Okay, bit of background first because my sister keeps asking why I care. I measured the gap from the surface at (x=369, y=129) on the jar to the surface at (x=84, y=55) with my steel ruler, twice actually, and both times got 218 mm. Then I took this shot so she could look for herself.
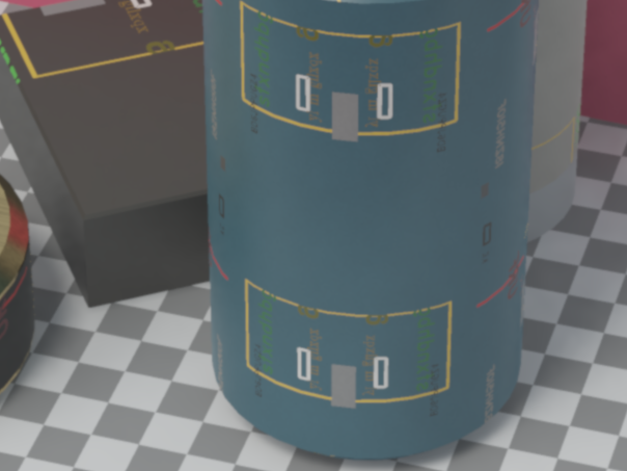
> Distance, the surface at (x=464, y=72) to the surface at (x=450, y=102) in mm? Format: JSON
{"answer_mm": 10}
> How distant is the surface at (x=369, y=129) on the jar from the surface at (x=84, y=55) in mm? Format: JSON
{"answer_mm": 218}
